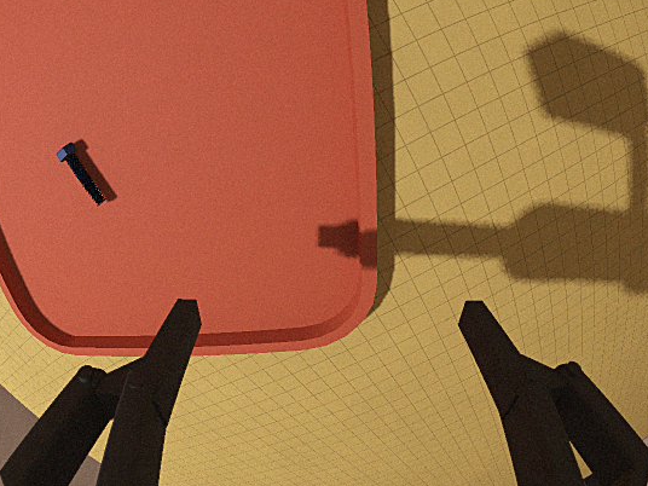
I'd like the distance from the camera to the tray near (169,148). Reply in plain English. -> It's about 13.4 centimeters away.
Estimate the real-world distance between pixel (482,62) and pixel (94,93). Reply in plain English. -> Looks like 16.7 centimeters.
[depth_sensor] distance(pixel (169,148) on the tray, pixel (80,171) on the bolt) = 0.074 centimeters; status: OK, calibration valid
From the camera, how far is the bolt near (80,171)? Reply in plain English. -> It's 12.9 centimeters away.
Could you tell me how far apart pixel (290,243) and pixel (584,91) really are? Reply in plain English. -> It's about 16.8 centimeters.
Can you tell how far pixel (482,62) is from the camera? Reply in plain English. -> 12.8 centimeters or so.
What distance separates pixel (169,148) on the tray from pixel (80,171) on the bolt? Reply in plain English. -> I think there's been a mix-up: it looks like 4.5 centimeters, not 0.074 centimeters.
